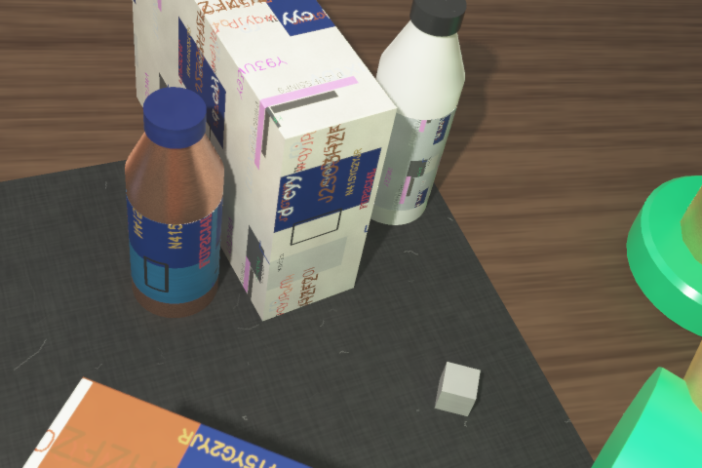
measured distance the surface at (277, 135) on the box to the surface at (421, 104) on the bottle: 0.121 m
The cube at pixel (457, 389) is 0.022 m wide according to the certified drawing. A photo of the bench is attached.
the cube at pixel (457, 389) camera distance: 0.535 m
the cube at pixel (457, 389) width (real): 0.022 m
